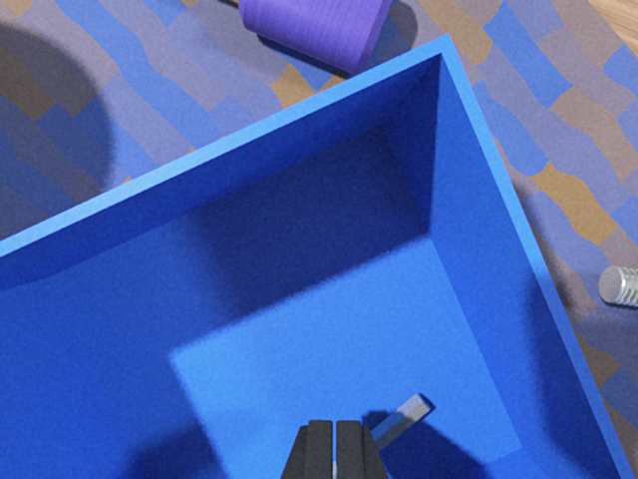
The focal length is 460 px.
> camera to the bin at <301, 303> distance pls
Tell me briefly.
Close to 0.15 metres.
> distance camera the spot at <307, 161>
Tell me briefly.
Somewhere near 0.146 metres.
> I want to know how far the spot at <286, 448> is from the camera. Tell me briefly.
Roughly 0.153 metres.
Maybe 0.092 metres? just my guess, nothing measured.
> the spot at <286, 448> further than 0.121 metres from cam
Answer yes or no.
yes
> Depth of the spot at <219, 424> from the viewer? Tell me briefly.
Around 0.153 metres.
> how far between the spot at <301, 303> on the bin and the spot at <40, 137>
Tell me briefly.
The distance is about 0.099 metres.
